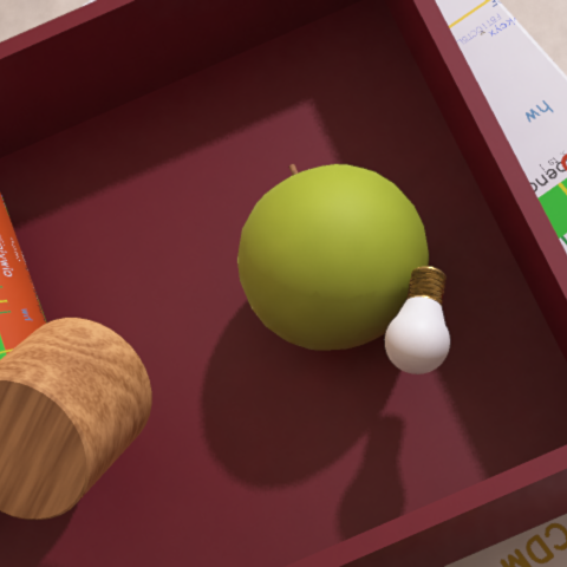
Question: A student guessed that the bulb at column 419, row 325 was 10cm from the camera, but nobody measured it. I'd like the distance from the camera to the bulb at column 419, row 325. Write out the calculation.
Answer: Actual span ≈ 1.9 cm
Edges: (392, 320), (443, 320)
Apparent span = 443 − 392 = 51 px
Focal length ≈ 1530 px
Depth = focal length × actual span / apparent span = 1530 × 1.9 / 51 = 57.0 cm
